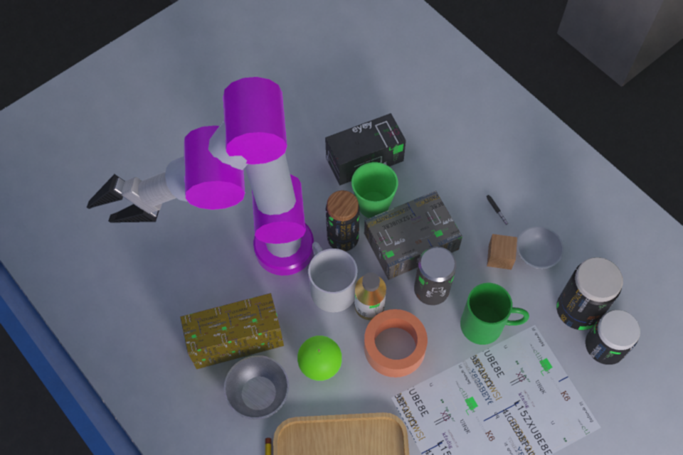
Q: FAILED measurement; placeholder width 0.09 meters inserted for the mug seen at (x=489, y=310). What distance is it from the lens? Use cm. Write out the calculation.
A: Actual size ≈ 11.1 cm
Opposite edges: (466, 337), (509, 295)
Size in pixels = √((509 - 466)² + (337 - 295)²) = 60 px
Focal length ≈ 860 px
Distance = focal length · actual size / size in pixels = 860 · 11.1 / 60 = 159.1 cm
